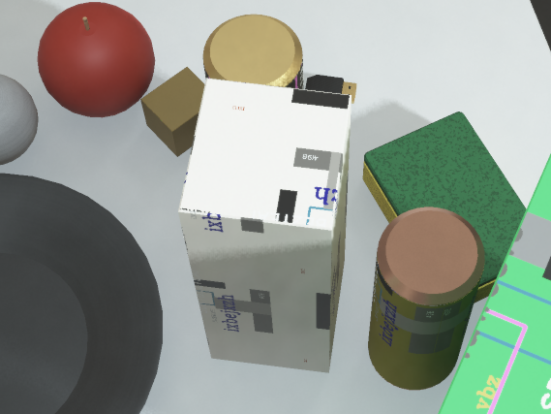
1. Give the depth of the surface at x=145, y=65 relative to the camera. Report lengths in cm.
75.5 centimeters.
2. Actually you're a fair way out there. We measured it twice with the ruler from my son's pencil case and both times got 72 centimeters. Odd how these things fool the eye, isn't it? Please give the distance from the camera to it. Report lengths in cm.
72 centimeters.
